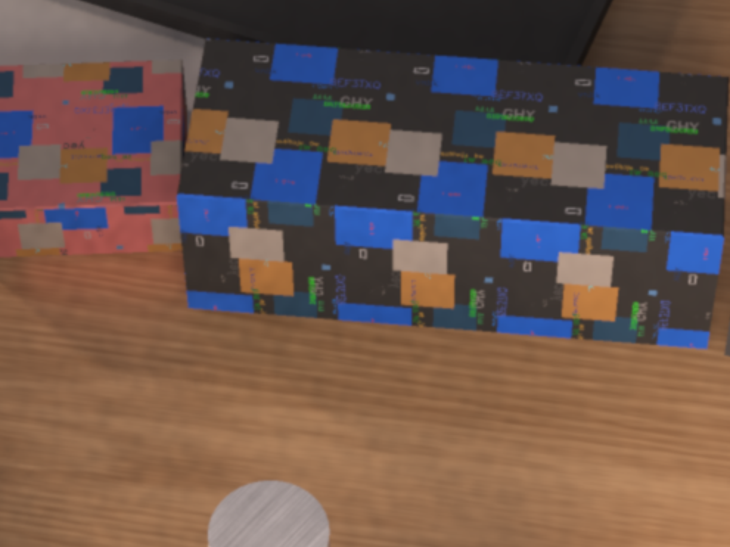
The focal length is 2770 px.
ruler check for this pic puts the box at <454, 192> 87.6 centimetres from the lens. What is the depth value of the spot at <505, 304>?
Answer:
90.6 centimetres.
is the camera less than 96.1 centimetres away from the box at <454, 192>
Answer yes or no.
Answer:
yes
